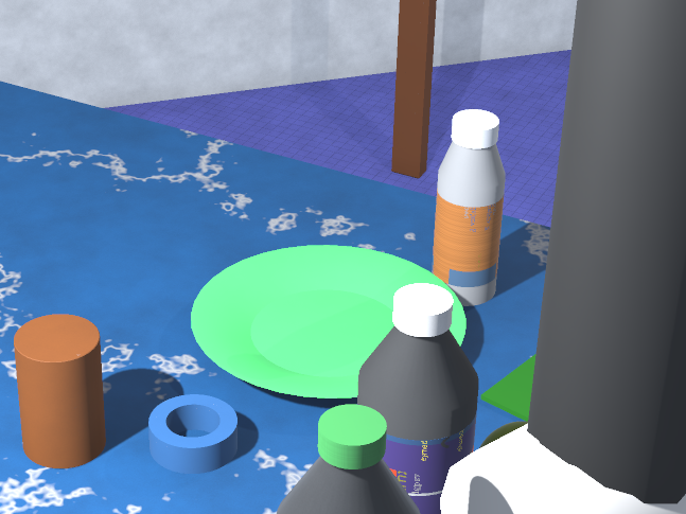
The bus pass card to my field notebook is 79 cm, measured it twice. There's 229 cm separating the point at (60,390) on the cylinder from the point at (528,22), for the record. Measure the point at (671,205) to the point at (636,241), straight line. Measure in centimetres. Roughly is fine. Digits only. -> 2
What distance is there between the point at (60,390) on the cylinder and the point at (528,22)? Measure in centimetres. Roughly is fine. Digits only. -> 229
